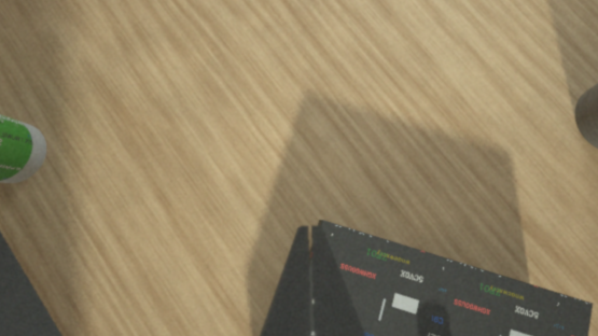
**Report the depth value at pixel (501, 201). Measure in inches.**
11.1 inches

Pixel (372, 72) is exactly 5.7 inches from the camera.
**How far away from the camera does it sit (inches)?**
5.7 inches

